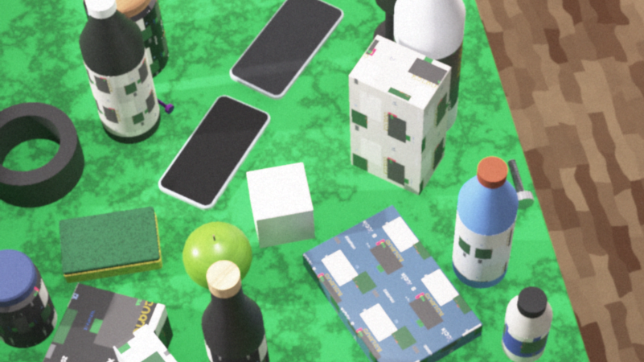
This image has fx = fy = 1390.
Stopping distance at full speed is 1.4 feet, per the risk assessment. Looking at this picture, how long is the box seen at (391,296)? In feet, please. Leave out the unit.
0.6

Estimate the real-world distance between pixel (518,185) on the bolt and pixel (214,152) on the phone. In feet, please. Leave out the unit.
1.2

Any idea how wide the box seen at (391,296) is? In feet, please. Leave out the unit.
0.4

